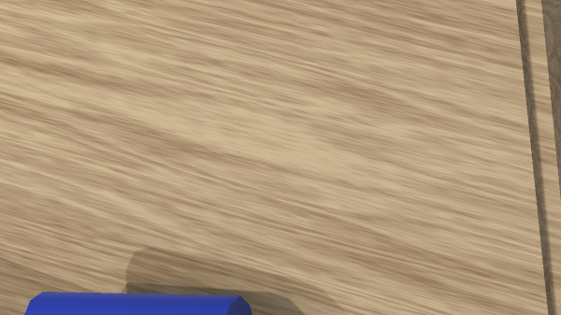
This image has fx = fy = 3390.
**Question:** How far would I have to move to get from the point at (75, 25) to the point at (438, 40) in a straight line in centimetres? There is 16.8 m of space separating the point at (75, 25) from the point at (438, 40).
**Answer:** I think there's been a mix-up: it looks like 16.8 centimeters, not 16.8 m.

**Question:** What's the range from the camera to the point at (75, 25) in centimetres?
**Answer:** 129 centimeters

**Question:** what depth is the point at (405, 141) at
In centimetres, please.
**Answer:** 122.7 centimeters

